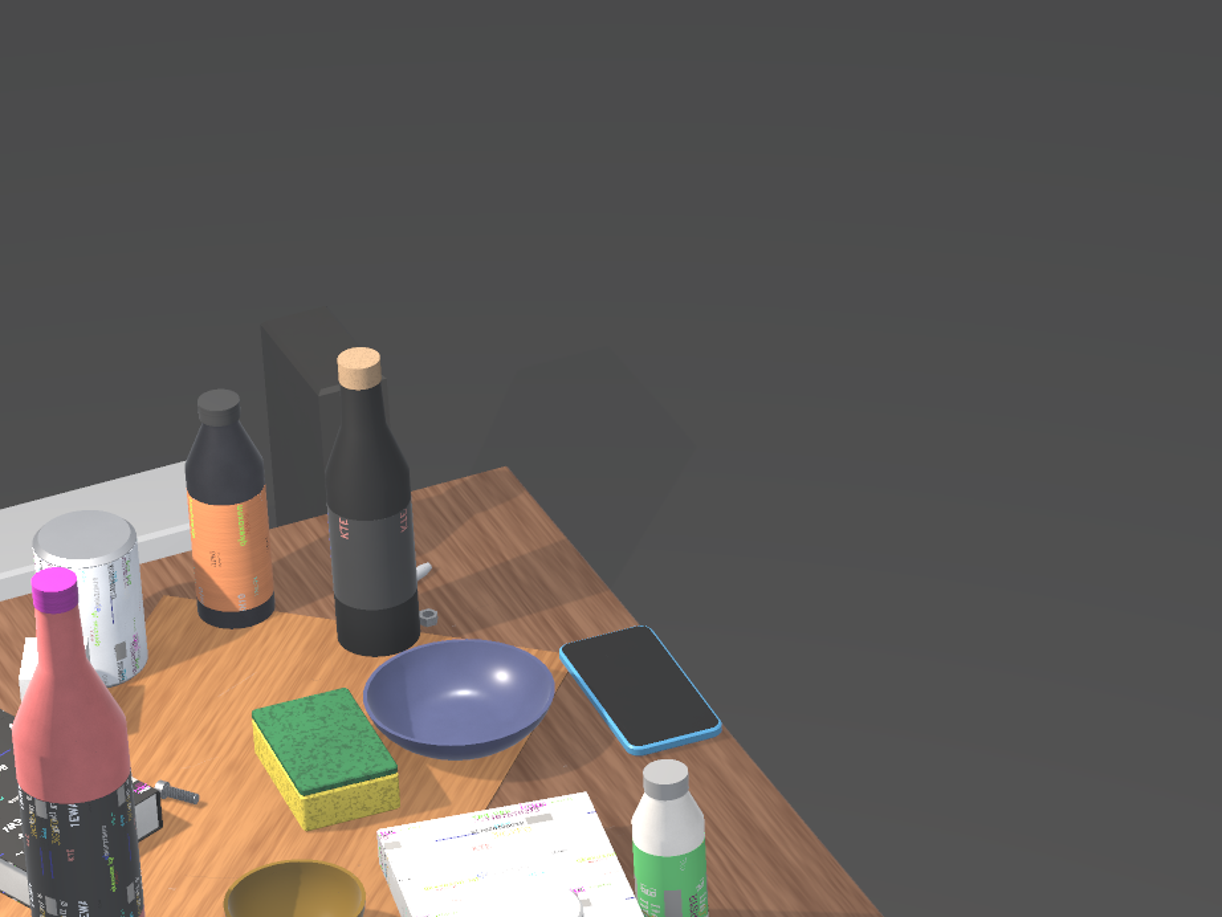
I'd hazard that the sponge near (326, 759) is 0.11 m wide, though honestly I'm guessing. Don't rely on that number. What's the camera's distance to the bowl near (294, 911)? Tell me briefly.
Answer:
It's 4.79 m away.
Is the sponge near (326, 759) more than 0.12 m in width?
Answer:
Nope
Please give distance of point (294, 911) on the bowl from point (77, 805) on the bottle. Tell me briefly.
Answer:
roughly 0.2 m
